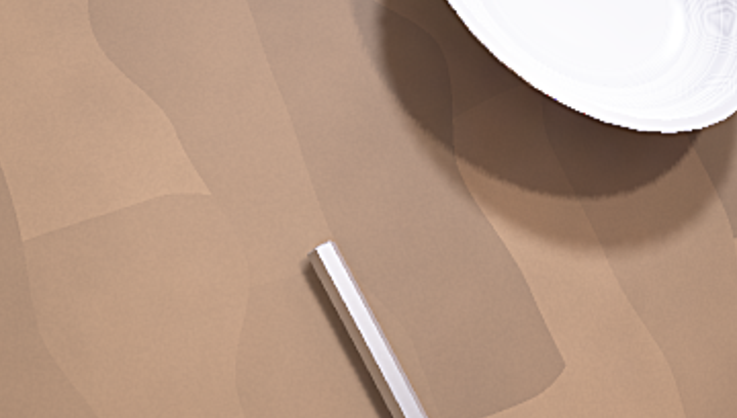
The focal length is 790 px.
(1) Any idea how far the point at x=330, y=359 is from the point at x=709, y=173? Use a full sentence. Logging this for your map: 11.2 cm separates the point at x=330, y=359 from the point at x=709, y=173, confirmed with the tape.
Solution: The vector from the point at x=330, y=359 to the point at x=709, y=173 has a length of 11.2 cm.
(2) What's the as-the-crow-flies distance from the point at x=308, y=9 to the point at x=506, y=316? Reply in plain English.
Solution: Straight-line distance, the point at x=308, y=9 to the point at x=506, y=316: 8.5 cm.
